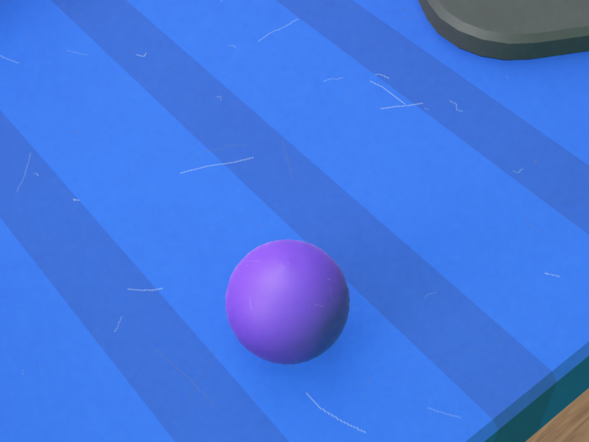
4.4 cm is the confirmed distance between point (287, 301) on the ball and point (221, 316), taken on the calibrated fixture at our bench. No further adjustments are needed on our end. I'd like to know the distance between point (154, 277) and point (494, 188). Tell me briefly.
I get 12.3 cm.
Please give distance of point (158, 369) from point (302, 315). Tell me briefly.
Straight line: 5.4 cm.
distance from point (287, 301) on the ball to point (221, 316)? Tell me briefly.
Using the given value, 4.4 cm.
